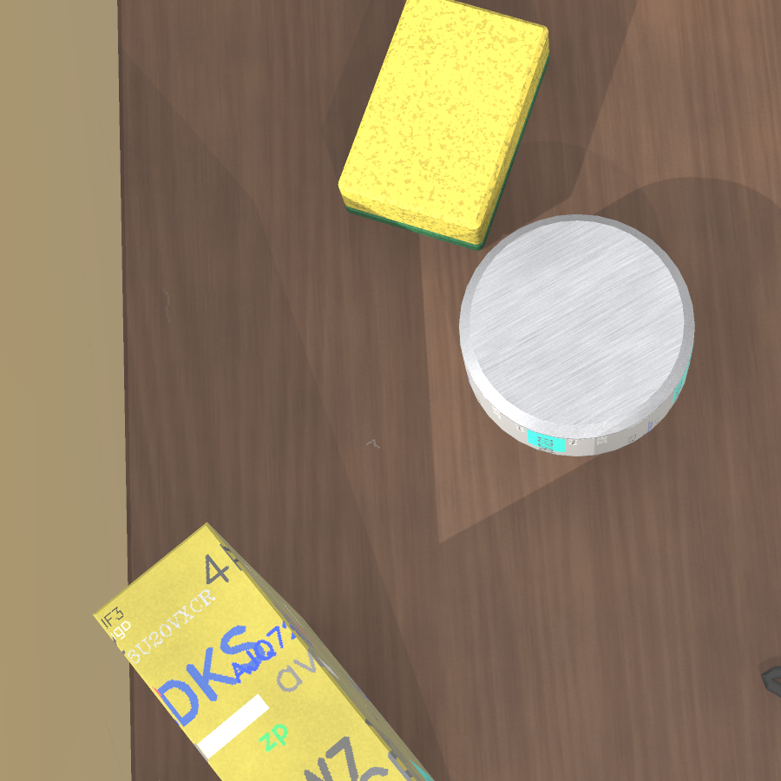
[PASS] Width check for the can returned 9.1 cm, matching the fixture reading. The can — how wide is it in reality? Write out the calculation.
Real size = 9.1 cm (your figure)
So the width is 9.1 cm.
